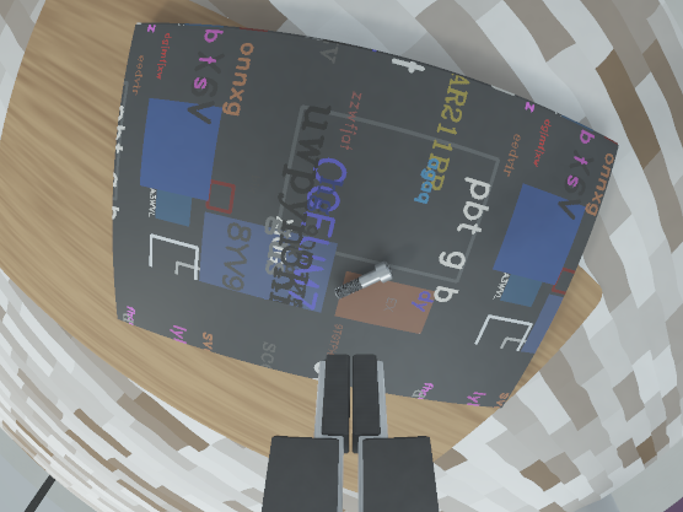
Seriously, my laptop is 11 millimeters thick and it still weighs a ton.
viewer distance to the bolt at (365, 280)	135 millimeters
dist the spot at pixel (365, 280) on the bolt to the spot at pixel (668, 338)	215 millimeters
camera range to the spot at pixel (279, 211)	133 millimeters
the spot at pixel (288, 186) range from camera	129 millimeters
